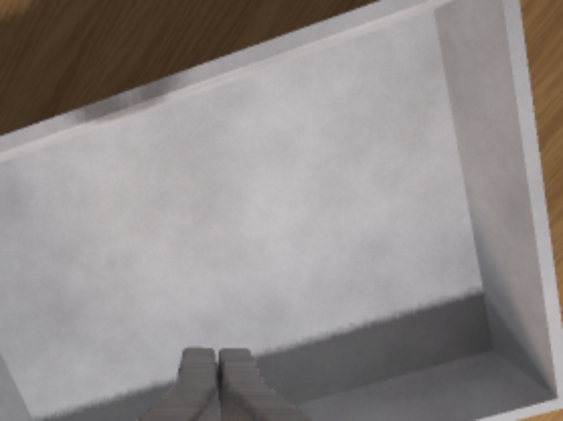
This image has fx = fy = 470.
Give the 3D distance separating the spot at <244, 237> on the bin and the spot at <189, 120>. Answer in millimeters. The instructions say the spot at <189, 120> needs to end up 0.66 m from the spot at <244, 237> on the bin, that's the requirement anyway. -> 62
